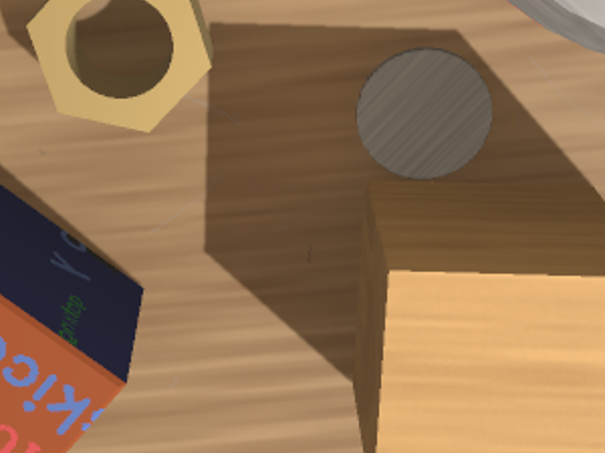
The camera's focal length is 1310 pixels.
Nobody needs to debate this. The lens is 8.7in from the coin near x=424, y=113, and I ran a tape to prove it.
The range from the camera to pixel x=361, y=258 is 9in.
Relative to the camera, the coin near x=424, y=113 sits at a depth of 8.7in.
